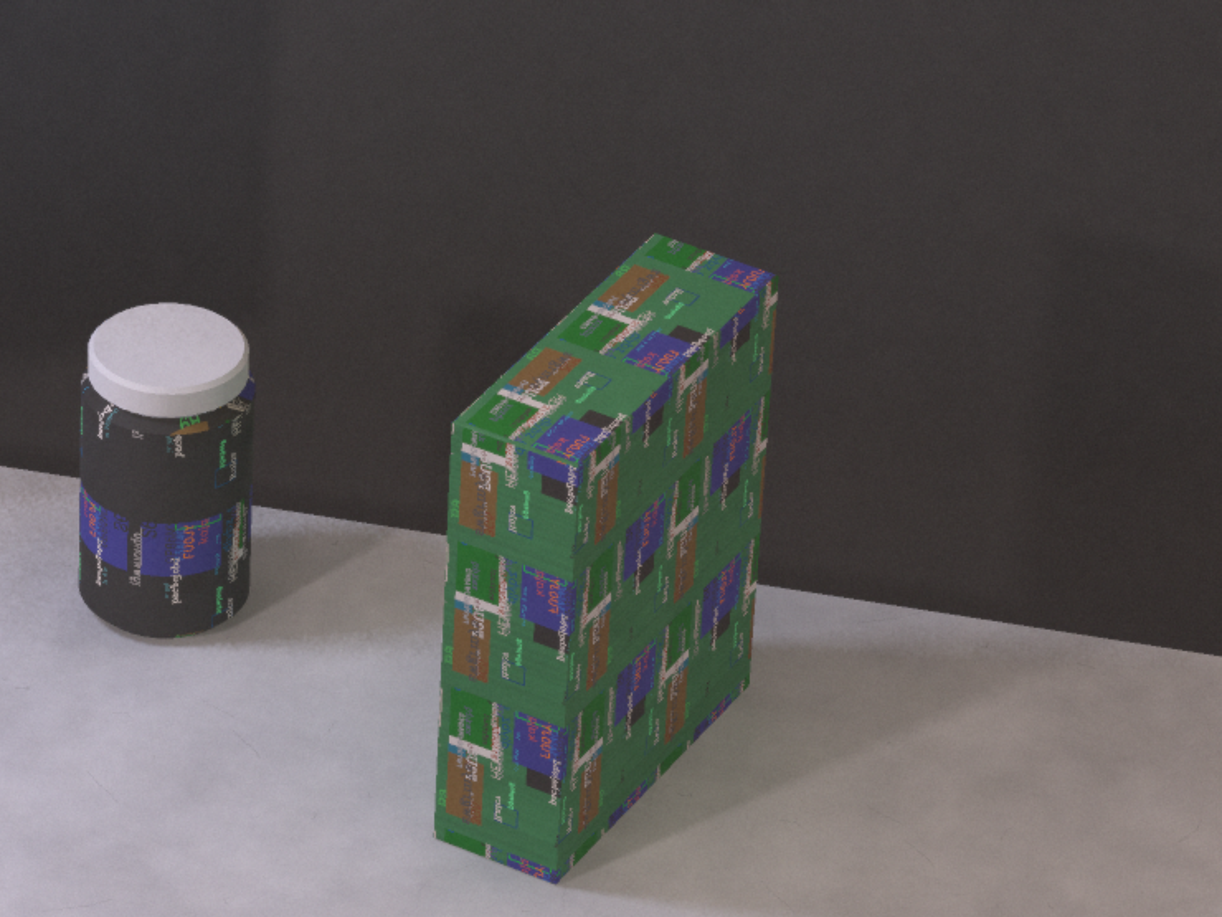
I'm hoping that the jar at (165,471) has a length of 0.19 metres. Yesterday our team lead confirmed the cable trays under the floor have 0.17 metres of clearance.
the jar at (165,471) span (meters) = 0.14
